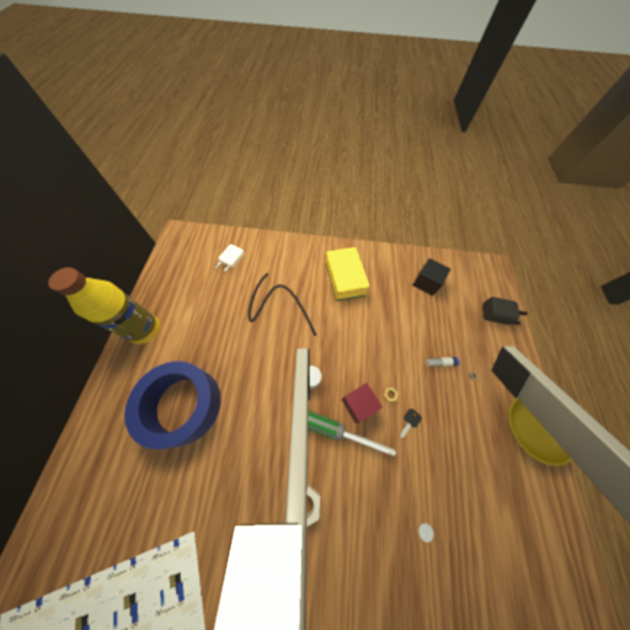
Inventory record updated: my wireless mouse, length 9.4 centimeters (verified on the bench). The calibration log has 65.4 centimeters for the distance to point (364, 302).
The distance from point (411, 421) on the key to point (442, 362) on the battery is 14.8 centimeters.
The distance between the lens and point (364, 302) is 65.4 centimeters.
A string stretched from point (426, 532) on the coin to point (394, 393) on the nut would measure 23.5 centimeters.
